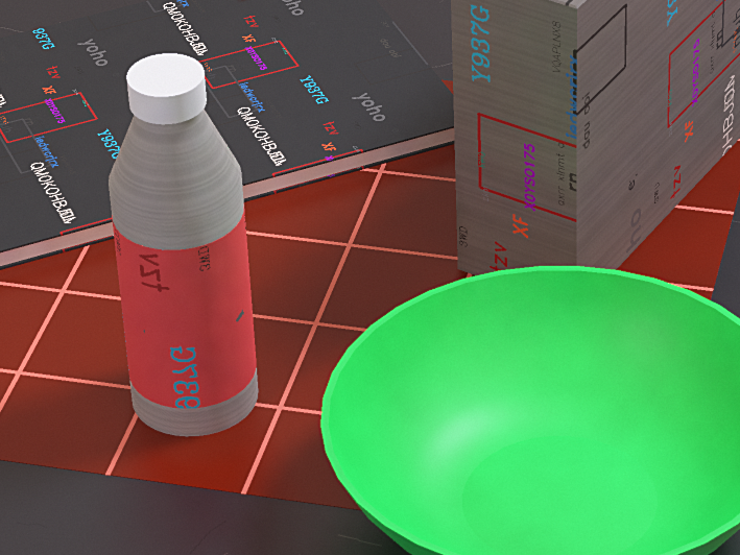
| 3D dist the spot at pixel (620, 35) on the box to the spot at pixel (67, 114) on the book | 30 centimeters. |
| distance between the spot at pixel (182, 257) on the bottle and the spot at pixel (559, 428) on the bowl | 17 centimeters. |
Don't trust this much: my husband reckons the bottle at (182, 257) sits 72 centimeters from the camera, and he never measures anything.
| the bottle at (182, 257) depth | 123 centimeters. |
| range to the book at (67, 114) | 146 centimeters. |
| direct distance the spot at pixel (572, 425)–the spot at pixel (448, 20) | 32 centimeters. |
